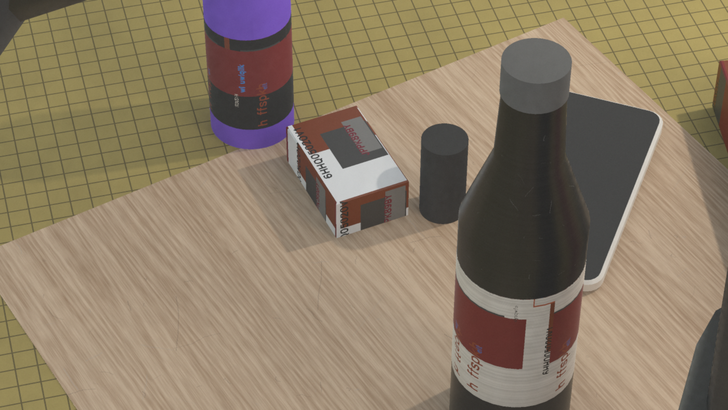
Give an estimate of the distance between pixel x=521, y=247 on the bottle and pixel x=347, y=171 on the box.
Approximately 22.6 cm.
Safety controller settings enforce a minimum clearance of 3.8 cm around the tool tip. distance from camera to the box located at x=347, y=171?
Approximately 112 cm.
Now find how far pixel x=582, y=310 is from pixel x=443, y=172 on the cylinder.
Approximately 10.5 cm.
